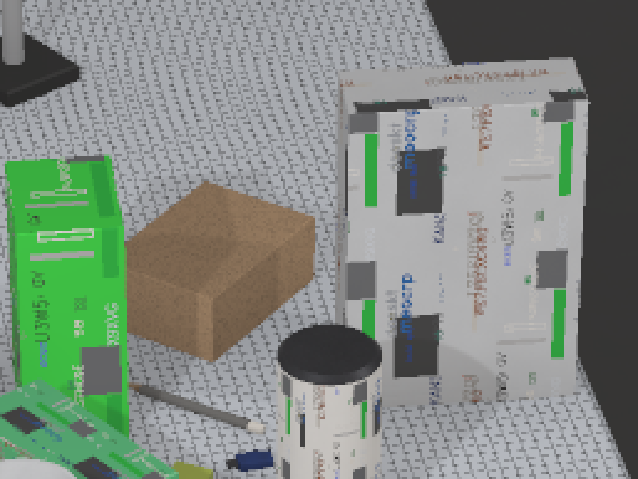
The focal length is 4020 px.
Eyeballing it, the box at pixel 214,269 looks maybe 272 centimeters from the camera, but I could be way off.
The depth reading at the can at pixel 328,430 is 248 centimeters.
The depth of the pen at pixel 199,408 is 264 centimeters.
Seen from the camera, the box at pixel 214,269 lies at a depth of 270 centimeters.
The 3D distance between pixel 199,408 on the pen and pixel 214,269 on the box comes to 11 centimeters.
